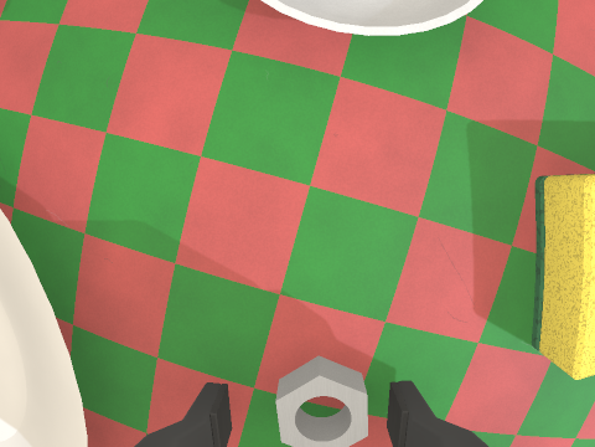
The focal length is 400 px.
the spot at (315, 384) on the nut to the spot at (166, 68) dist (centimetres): 12.6
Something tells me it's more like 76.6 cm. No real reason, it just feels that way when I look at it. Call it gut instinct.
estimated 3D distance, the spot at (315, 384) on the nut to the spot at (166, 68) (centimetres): 12.6
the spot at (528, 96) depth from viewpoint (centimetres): 13.5
